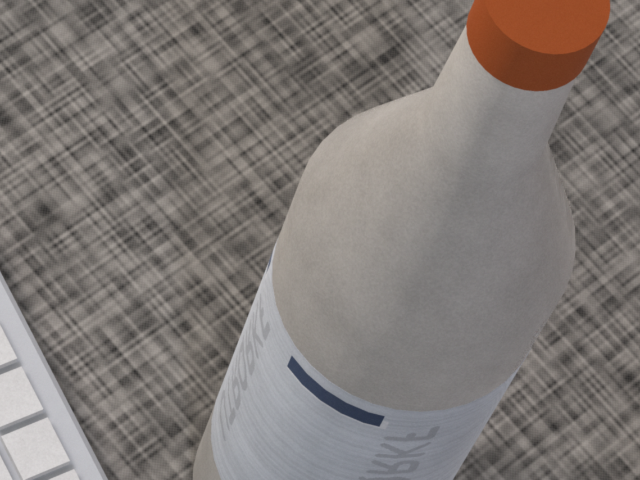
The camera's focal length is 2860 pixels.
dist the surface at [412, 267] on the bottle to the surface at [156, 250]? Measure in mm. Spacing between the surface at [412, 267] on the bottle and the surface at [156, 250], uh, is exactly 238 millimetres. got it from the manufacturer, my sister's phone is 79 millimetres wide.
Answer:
238 millimetres
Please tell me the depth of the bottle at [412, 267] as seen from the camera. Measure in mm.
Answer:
722 millimetres
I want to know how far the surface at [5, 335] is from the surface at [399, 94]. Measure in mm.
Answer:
173 millimetres
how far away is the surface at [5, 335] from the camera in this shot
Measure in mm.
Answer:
907 millimetres
